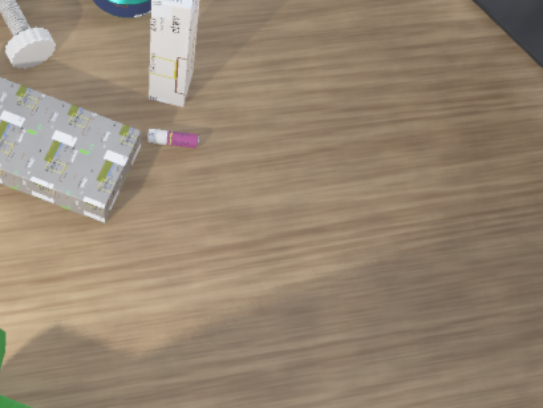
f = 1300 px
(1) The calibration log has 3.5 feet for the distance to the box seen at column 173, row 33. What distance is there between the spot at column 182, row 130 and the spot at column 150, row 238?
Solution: 0.4 feet
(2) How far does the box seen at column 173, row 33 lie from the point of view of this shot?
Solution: 3.5 feet
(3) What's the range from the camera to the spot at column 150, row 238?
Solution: 3.7 feet
